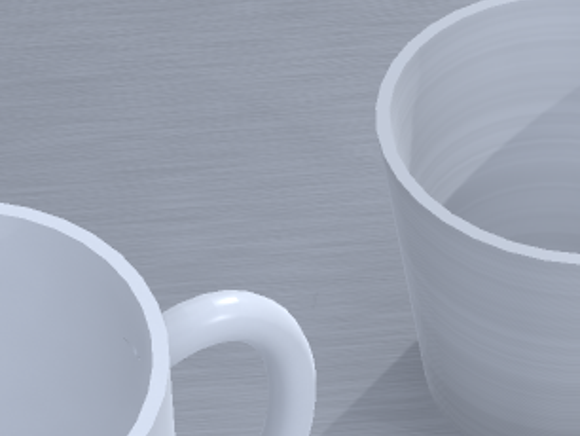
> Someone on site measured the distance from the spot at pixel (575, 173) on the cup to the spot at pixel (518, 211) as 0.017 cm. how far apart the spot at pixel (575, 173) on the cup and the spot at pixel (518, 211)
I think there's been a mix-up: it looks like 0.017 m, not 0.017 cm.
